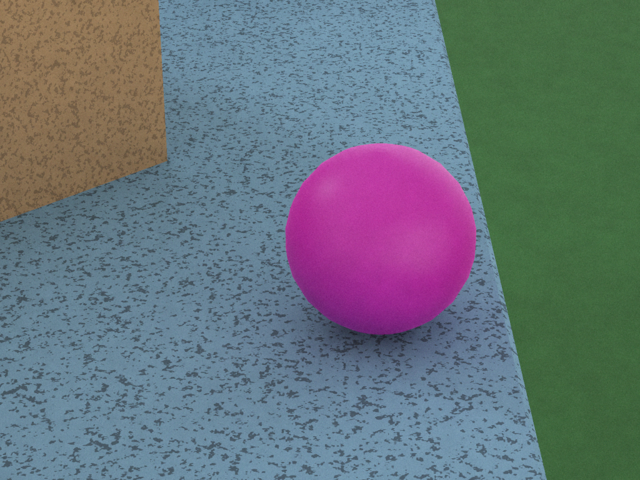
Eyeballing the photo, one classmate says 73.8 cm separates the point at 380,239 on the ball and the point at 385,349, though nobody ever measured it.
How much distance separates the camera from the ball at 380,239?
Maybe 44.1 cm.

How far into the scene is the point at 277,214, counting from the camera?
Roughly 55.3 cm from the viewpoint.

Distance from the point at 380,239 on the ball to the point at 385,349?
Estimated: 4.2 cm.

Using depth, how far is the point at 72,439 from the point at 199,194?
Around 16.1 cm, point to point.

